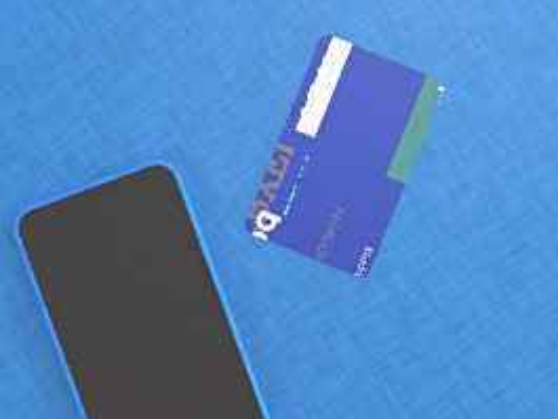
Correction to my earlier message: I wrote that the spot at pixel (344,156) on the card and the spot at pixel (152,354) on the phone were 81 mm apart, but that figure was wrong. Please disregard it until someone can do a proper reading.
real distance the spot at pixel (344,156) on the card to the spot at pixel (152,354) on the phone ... 111 mm
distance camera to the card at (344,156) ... 663 mm
